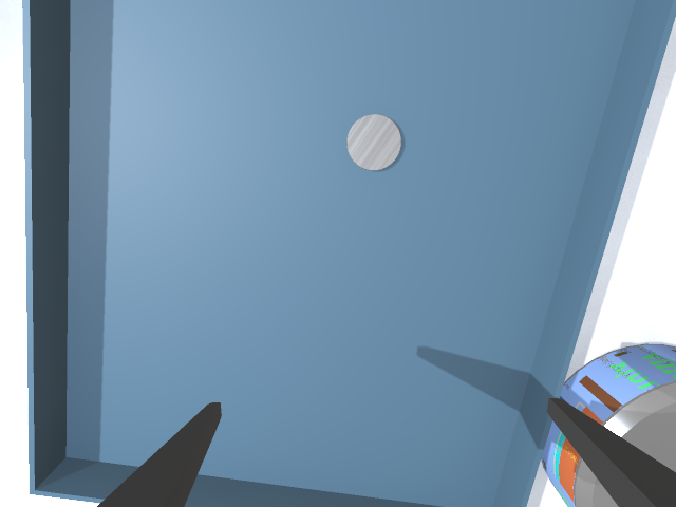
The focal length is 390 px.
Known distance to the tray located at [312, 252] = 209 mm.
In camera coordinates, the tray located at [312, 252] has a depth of 209 mm.
